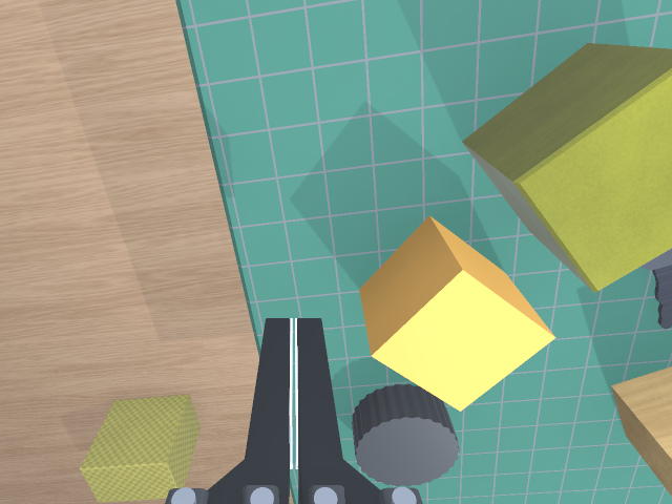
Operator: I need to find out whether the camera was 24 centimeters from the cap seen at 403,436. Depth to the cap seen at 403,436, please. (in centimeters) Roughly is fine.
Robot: 20 centimeters
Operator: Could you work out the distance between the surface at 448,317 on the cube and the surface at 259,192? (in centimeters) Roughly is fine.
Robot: 8 centimeters
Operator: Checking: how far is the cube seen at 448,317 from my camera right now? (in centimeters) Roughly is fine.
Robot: 14 centimeters
